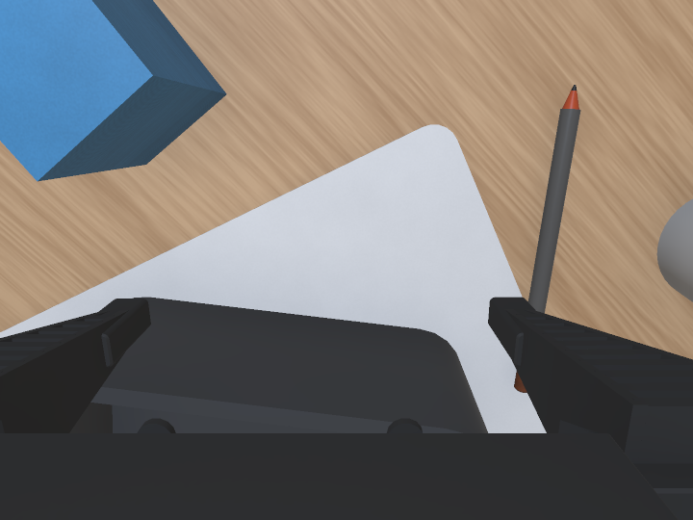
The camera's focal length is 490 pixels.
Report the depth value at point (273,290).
22 cm.
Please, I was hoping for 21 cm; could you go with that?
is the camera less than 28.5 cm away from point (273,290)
Yep.
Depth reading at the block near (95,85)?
13.3 cm.
